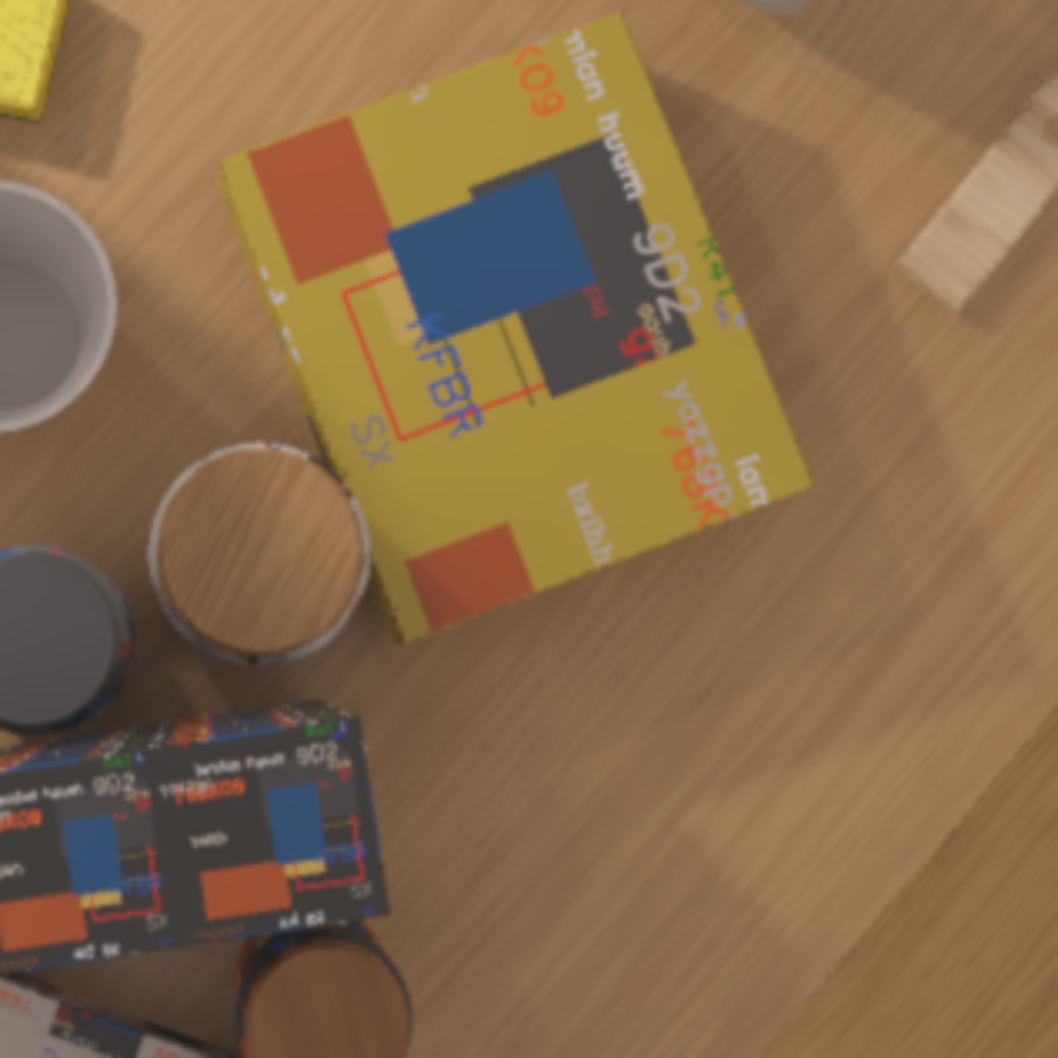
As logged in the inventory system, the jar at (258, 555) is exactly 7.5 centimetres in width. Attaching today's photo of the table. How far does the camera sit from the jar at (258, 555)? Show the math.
Real span ≈ 7.5 cm (as stated)
Endpoints: (151, 554), (368, 554)
Span in the image = 368 - 151 = 217 px
Focal length ≈ 2900 px
Distance = focal length · real span / span in the image = 2900 · 7.5 / 217 = 100.2 cm
